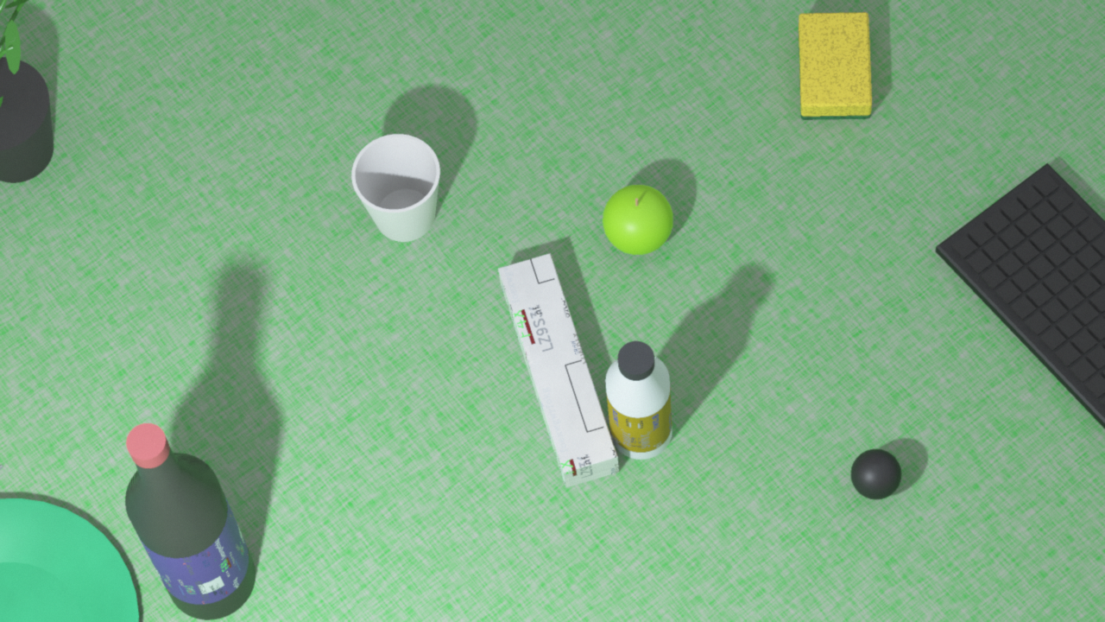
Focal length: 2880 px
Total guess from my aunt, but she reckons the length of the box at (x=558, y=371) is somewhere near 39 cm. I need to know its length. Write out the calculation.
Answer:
Depth: about 247.9 cm
Endpoints: (523, 261), (593, 479)
Apparent span = sqrt((593 - 523)^2 + (479 - 261)^2) = 229 px
Real span = depth * apparent span / focal length = 247.9 * 229 / 2880 = 19.7 cm
